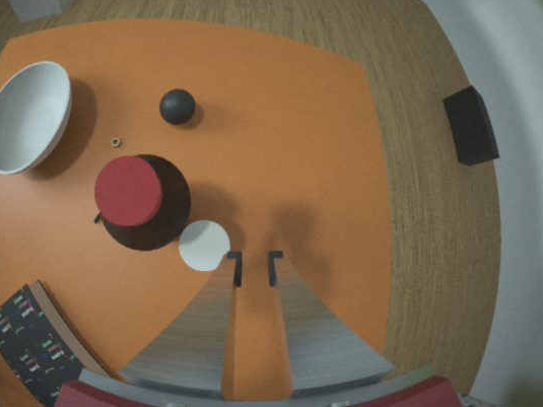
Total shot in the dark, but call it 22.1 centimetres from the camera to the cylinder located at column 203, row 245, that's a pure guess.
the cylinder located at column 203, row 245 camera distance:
16.9 centimetres
